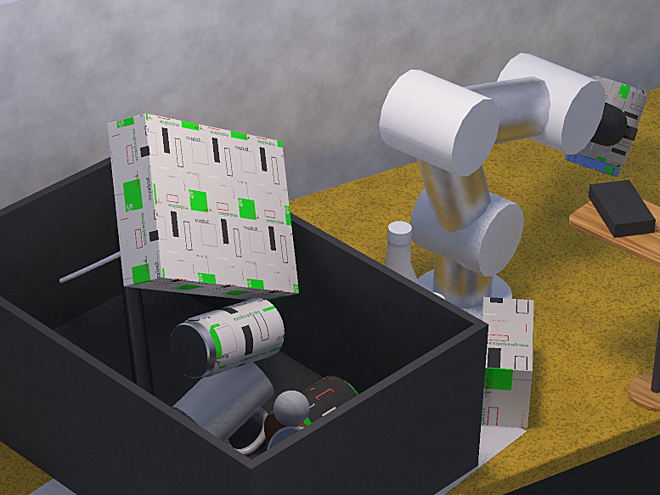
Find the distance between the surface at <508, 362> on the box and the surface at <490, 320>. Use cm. 9 cm
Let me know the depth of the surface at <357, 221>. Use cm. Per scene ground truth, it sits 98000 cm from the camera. About 357 cm, going by the photo. Is 98000 cm a typo?
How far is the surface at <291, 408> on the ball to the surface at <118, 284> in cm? 55 cm
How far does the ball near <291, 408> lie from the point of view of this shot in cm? 291 cm
